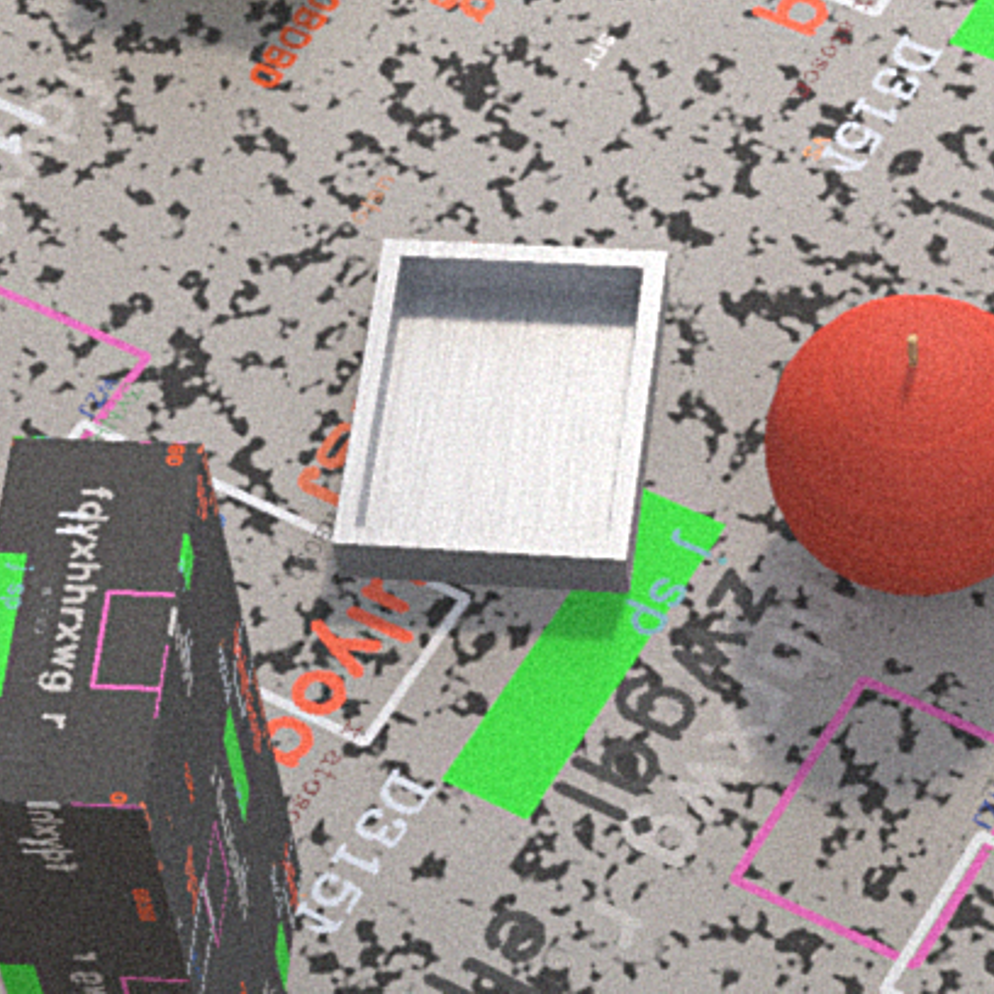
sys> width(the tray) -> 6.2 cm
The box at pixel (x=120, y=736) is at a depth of 86.9 cm.
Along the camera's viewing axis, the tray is 108.2 cm out.
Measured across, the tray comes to 6.2 cm.
